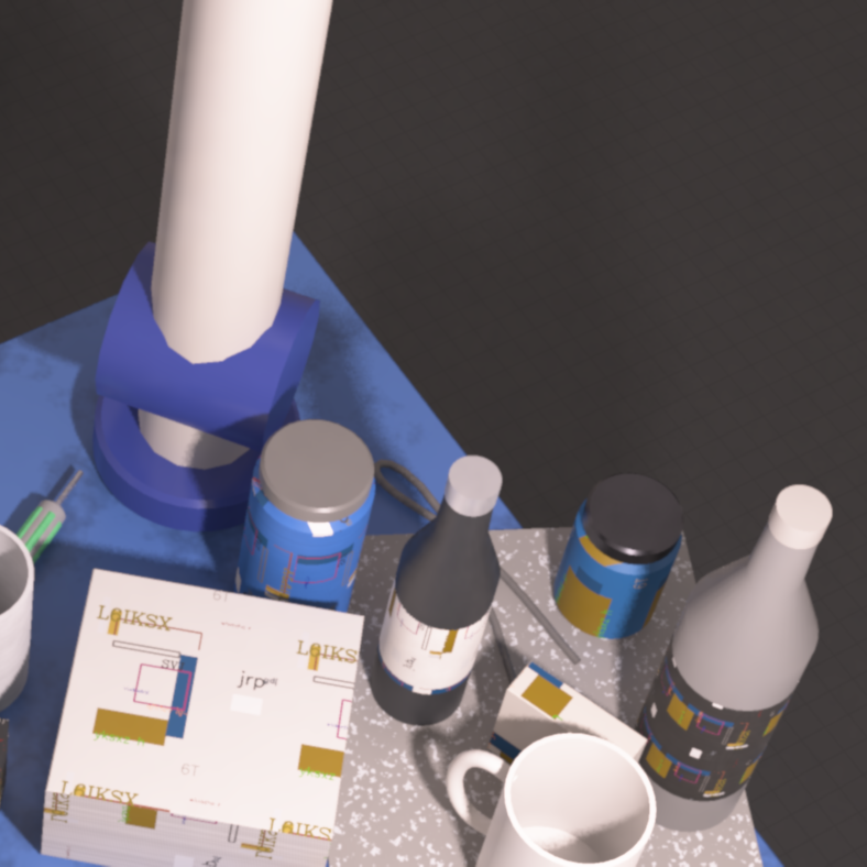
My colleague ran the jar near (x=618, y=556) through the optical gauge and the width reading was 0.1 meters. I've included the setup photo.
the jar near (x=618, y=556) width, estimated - 0.1 meters
